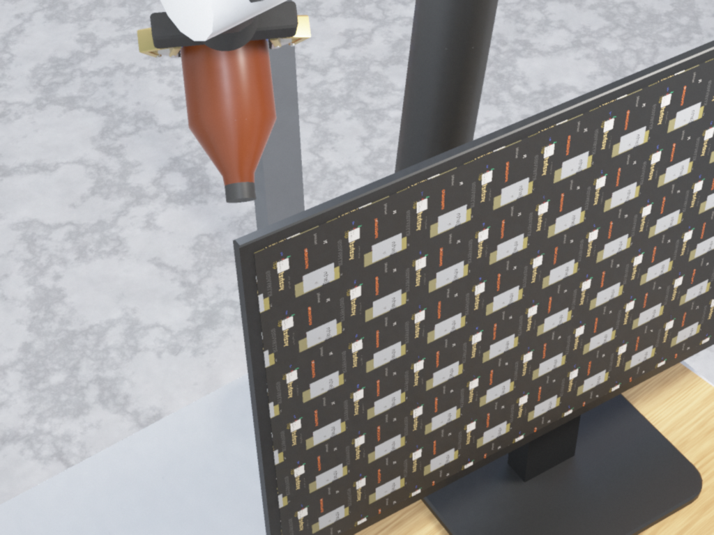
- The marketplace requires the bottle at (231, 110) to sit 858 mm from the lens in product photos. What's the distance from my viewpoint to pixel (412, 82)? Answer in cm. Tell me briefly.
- The depth at pixel (412, 82) is 105.9 cm.
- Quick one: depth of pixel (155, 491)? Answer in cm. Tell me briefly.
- The camera is separated from pixel (155, 491) by 117.2 cm.
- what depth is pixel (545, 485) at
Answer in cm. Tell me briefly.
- The depth of pixel (545, 485) is 115.6 cm.
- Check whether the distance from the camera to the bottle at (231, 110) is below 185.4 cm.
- Yes.
